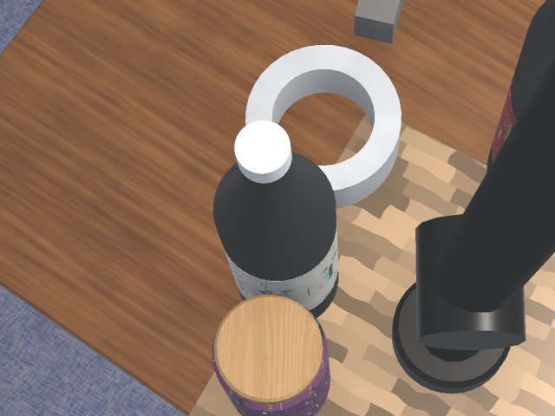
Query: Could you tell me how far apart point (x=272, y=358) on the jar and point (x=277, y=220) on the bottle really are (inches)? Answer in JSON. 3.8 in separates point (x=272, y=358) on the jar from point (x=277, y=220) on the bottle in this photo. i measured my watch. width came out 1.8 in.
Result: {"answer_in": 3.8}
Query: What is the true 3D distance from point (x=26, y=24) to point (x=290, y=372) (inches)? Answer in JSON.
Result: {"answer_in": 13.2}
